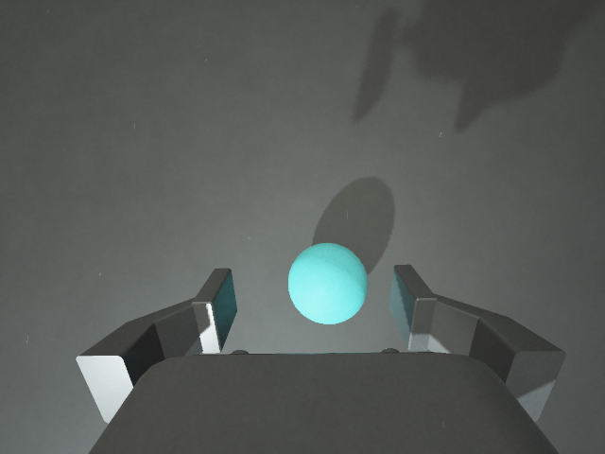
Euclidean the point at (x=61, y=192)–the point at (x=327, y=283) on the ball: 30.6 centimeters
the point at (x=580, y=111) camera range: 19.4 centimeters
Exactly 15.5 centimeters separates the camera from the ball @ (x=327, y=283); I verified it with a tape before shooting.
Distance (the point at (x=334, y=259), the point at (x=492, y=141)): 16.5 centimeters
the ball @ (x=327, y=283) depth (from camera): 15.5 centimeters
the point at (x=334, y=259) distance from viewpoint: 16.2 centimeters
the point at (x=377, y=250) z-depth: 20.7 centimeters
